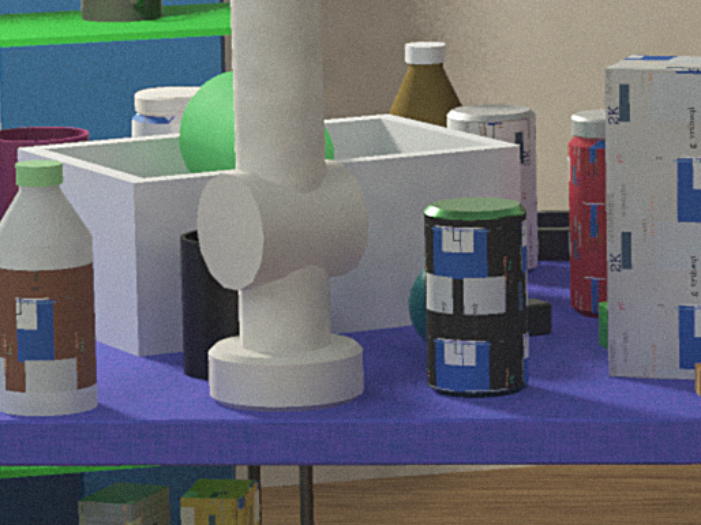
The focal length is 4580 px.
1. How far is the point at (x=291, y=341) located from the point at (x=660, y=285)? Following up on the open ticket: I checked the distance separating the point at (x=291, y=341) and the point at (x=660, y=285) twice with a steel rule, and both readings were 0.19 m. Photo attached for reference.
The answer is 0.19 m.
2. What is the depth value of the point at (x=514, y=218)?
2.24 m.
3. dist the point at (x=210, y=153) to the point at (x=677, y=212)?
0.31 m
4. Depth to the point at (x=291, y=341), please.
The depth is 2.23 m.
